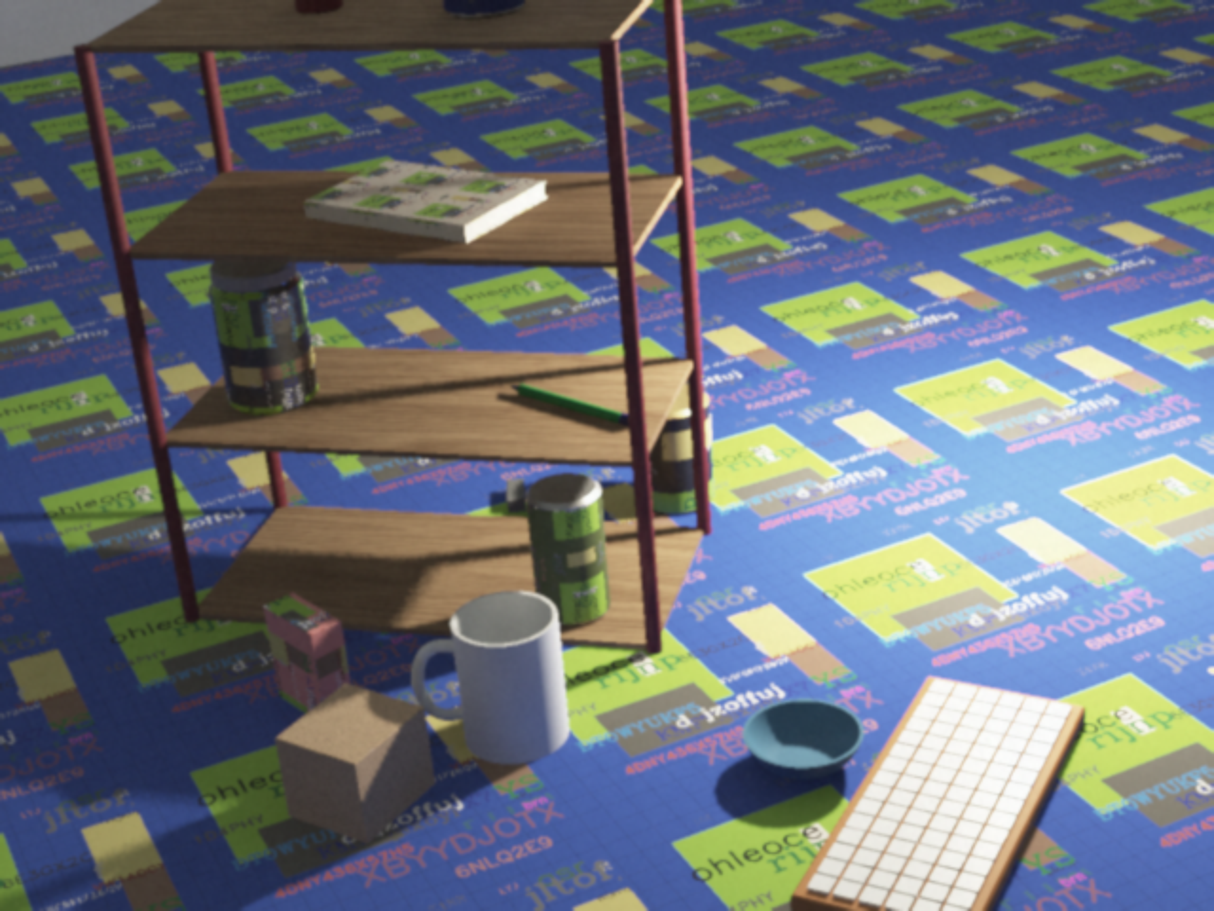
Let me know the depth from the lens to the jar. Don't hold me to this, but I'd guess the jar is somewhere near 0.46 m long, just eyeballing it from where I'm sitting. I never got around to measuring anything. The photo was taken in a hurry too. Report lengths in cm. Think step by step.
Physical size: about 13.7 cm
Edges: (252, 262), (275, 414)
Size in pixels = sqrt((275 - 252)^2 + (414 - 262)^2) = 154 px
Focal length: about 2020 px
Depth = focal length * physical size / size in pixels = 2020 * 13.7 / 154 = 179.7 cm
